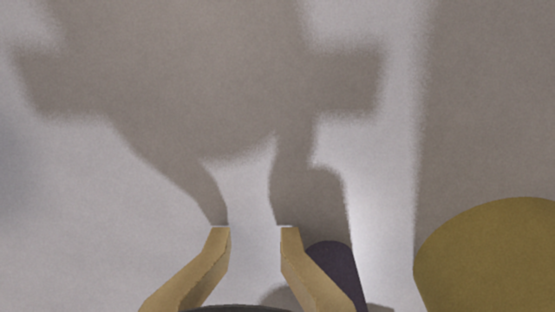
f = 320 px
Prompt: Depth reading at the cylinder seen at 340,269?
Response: The cylinder seen at 340,269 sits about 153 millimetres away.

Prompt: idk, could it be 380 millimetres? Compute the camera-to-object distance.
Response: The depth is 153 millimetres.

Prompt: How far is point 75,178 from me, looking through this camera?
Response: The camera is 149 millimetres from point 75,178.

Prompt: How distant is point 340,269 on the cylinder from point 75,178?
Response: About 130 millimetres apart.

